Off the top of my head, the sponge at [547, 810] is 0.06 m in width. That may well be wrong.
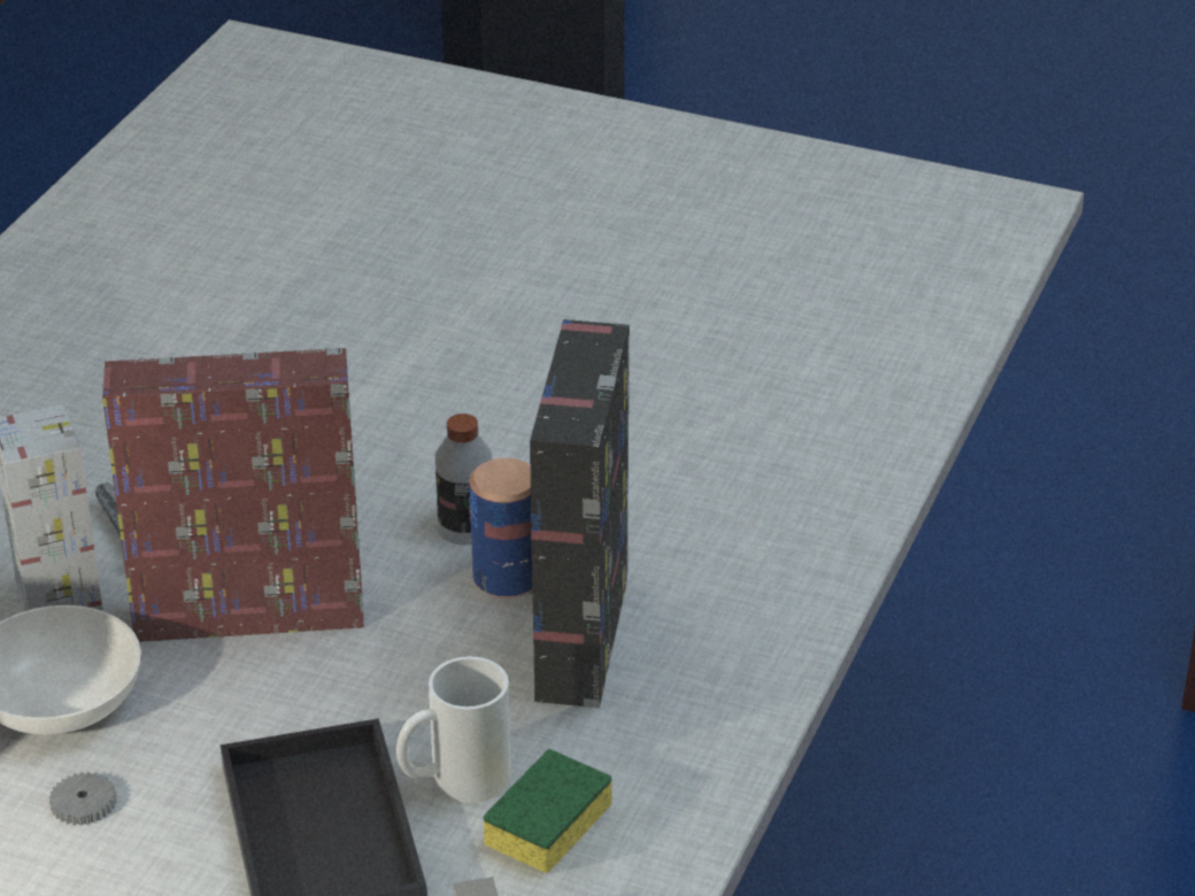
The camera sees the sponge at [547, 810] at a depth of 2.42 m.
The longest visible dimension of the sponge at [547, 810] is 0.11 m.
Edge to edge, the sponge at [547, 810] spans 0.07 m.
